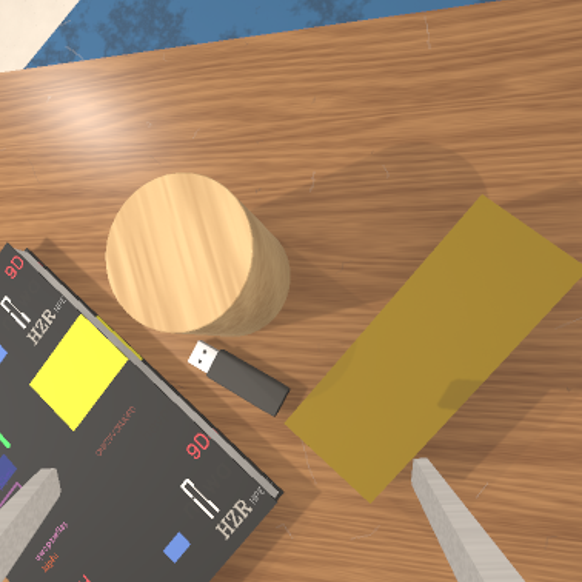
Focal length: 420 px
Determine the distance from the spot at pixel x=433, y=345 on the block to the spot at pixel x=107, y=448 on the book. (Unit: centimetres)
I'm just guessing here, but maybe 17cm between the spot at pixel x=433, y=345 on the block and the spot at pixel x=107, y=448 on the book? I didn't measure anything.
16 centimetres.
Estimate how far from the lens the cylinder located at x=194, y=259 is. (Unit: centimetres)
14.9 centimetres.
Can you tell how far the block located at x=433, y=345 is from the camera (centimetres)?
16.1 centimetres.
